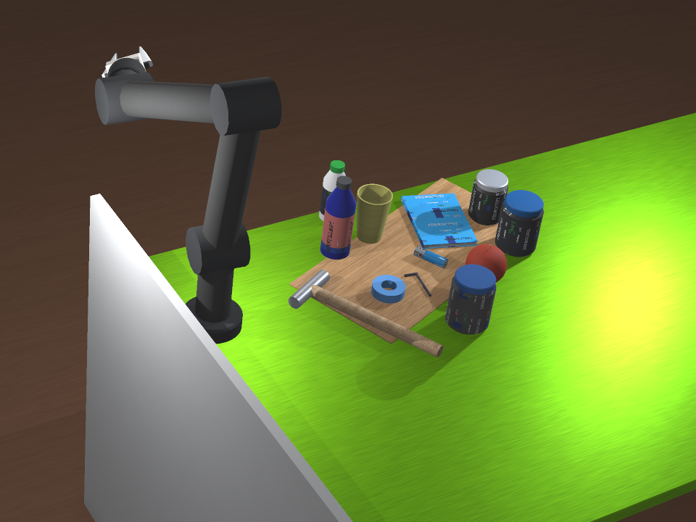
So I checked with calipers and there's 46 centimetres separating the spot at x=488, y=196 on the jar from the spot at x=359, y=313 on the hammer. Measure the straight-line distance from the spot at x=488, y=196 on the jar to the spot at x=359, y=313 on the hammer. 46 centimetres
